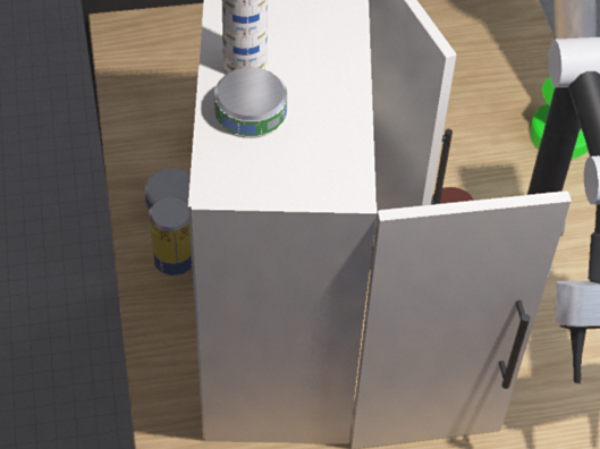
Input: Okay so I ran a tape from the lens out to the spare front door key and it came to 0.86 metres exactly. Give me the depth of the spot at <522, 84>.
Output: Around 2.31 metres.
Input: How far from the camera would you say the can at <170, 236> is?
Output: Around 1.95 metres.
